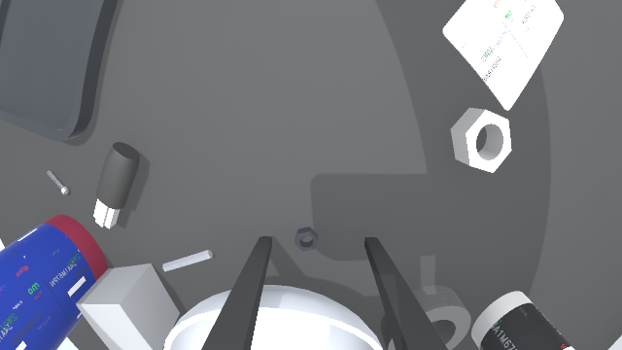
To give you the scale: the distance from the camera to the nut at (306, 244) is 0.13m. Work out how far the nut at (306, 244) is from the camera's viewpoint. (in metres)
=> 0.13
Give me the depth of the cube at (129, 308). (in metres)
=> 0.104
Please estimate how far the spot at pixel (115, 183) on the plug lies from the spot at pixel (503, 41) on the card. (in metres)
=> 0.204
